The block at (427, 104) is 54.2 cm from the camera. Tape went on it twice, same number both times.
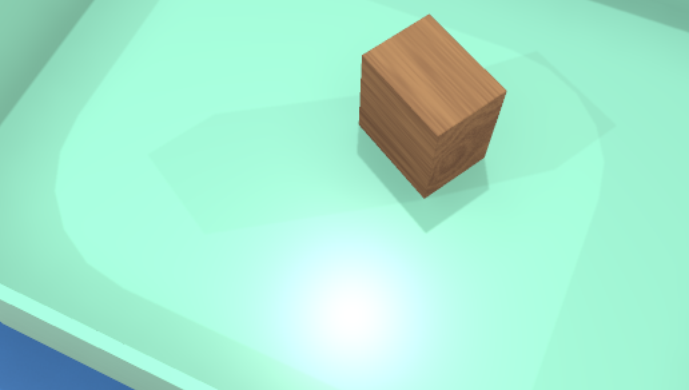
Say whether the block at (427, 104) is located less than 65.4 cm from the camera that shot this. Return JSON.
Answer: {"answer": true}
